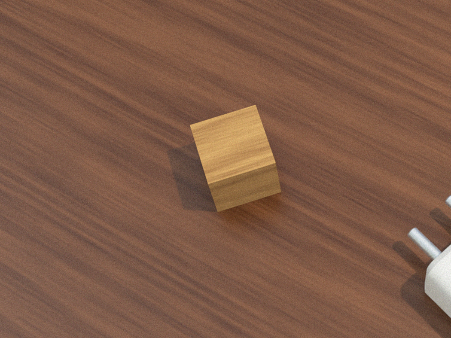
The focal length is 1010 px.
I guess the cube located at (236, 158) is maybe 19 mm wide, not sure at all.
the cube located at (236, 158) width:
26 mm.
